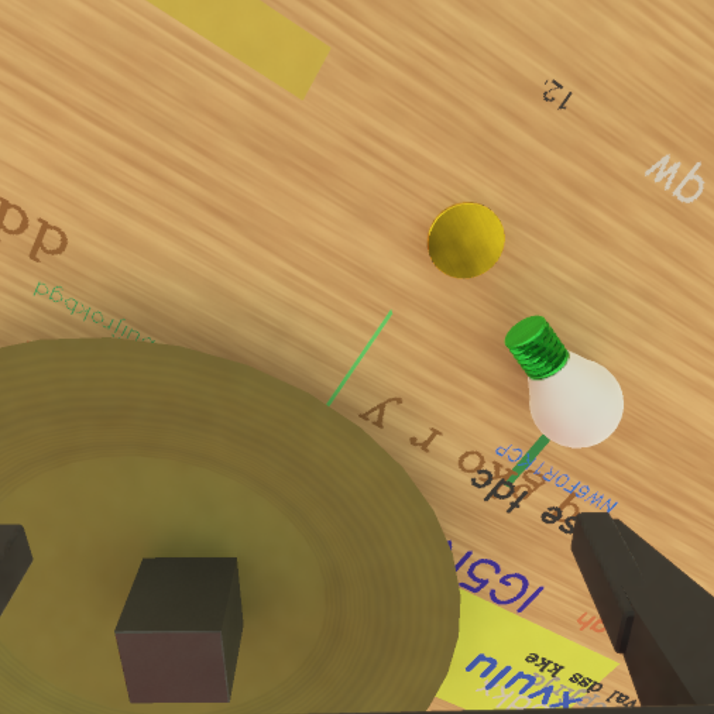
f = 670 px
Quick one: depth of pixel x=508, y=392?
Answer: approximately 187mm
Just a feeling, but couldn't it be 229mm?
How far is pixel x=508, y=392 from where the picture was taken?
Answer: approximately 187mm
